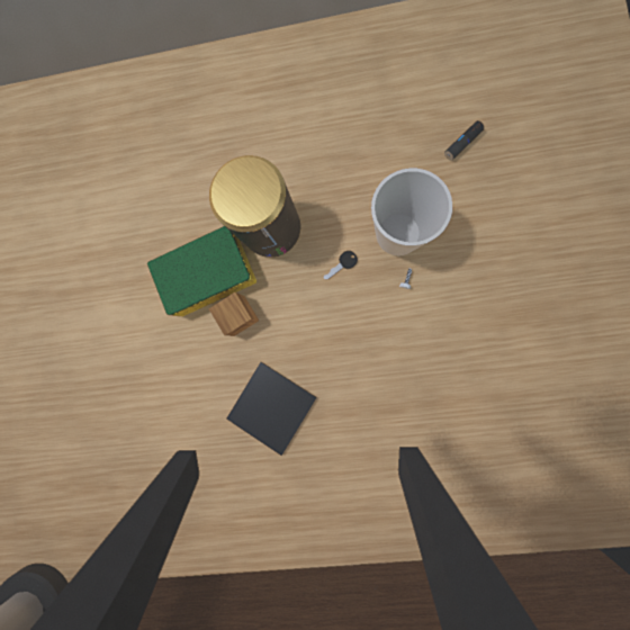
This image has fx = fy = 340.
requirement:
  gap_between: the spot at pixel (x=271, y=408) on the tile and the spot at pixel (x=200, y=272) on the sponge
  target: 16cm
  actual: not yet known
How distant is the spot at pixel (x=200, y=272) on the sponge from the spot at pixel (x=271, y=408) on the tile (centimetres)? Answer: 18
